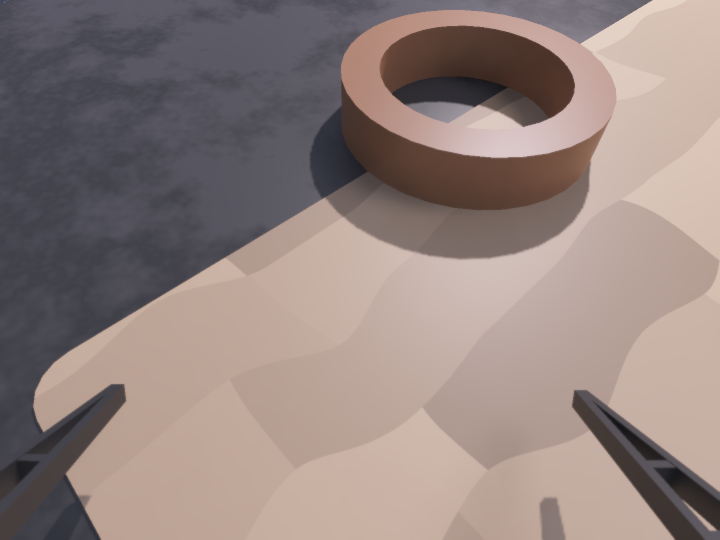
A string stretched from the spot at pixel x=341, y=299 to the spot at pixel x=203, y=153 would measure 92 mm.
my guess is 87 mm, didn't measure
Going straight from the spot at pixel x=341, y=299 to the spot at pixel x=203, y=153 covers 92 mm.
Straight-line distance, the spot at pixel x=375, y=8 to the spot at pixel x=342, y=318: 212 mm.
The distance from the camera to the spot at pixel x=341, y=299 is 154 mm.
